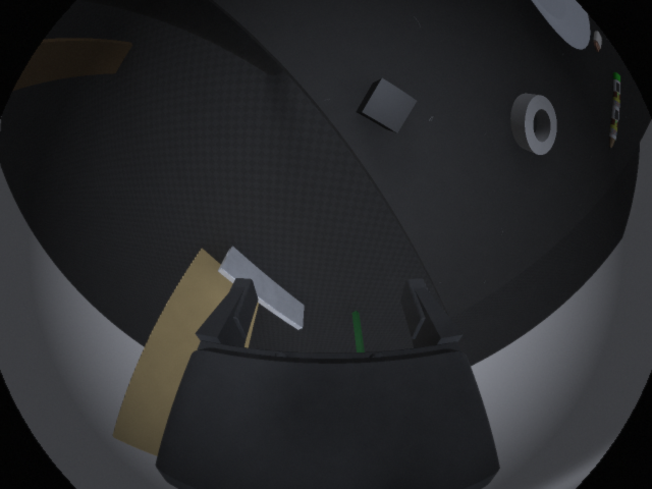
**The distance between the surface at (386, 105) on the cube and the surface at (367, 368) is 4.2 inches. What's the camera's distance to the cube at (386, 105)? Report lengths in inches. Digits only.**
3.4

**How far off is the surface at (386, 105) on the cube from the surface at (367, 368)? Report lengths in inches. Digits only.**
4.2

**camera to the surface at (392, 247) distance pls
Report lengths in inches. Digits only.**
42.1

